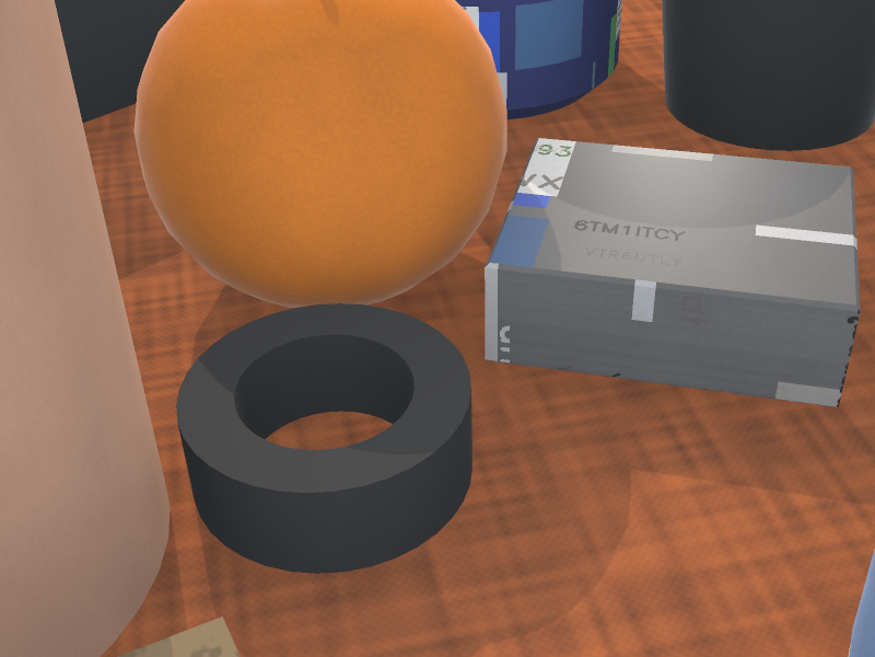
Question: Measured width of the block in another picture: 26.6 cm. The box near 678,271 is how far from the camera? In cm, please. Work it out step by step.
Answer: True span ≈ 7.0 cm
Endpoints: (496, 240), (859, 289)
Span in pixels = √((859 − 496)² + (289 − 240)²) = 366 px
Focal length ≈ 1180 px
Depth = focal length × true span / span in pixels = 1180 × 7.0 / 366 = 22.6 cm
